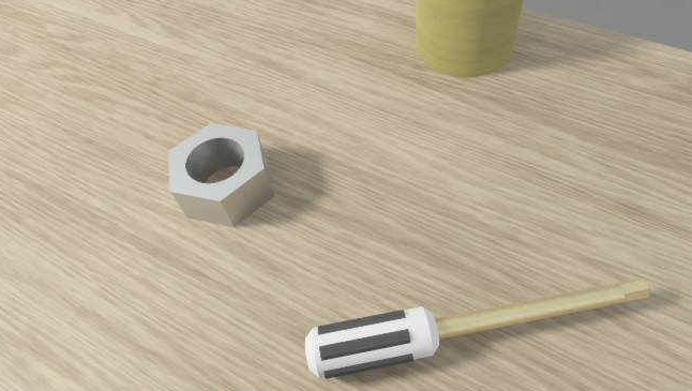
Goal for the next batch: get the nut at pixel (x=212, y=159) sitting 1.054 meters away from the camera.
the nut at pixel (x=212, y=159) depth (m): 0.232
